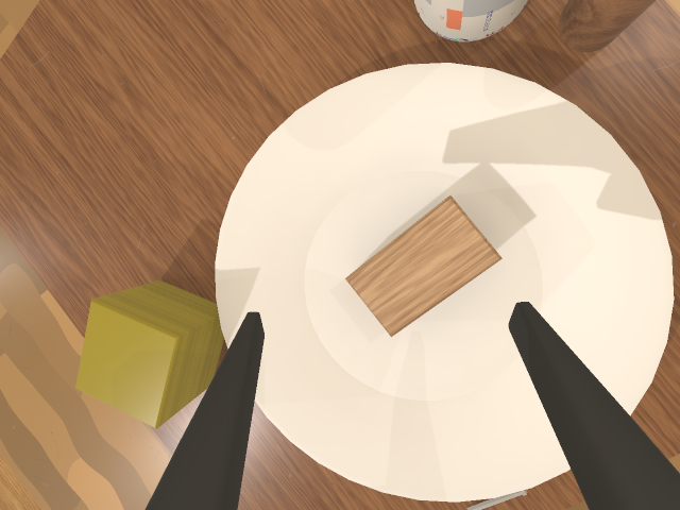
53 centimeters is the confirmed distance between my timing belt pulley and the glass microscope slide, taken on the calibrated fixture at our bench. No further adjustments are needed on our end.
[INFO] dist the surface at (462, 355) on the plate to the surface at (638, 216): 9.8 centimeters
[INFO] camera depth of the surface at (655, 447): 8.8 centimeters
